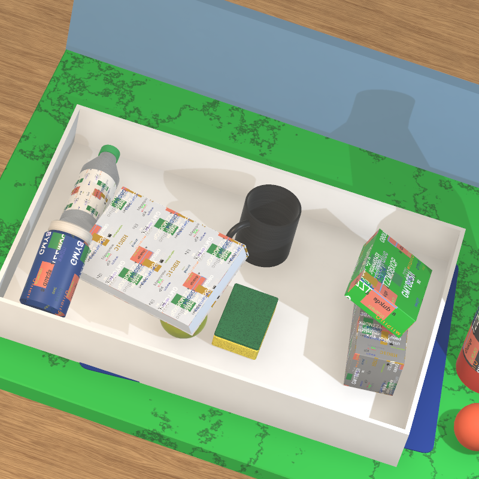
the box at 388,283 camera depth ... 3.21 m
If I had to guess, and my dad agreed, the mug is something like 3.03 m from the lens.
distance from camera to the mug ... 3.3 m
